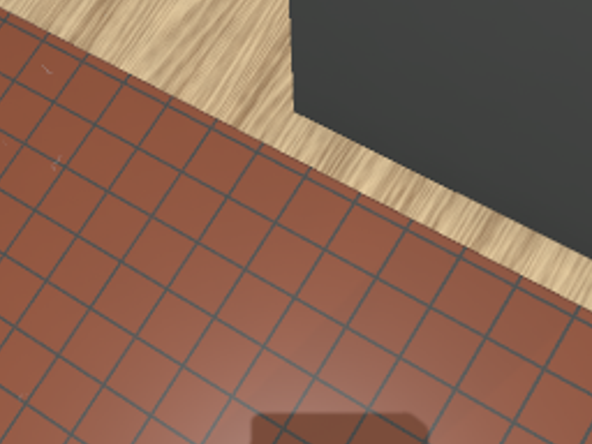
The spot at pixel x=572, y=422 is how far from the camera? The spot at pixel x=572, y=422 sits about 33.9 cm away.
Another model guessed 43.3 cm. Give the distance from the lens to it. Close to 33.9 cm.
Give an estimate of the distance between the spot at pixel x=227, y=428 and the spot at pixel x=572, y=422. Just about 15.8 cm.
